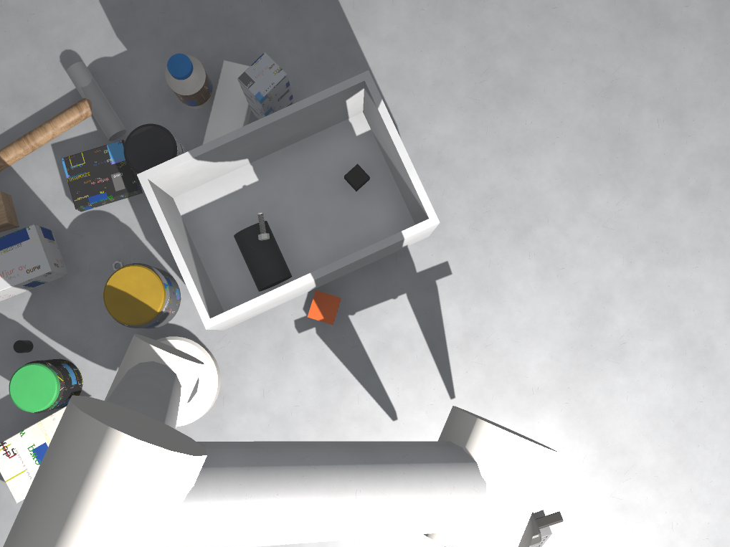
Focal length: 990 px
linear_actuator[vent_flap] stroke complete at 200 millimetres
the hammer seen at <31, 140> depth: 1298 millimetres
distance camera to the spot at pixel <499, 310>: 1319 millimetres
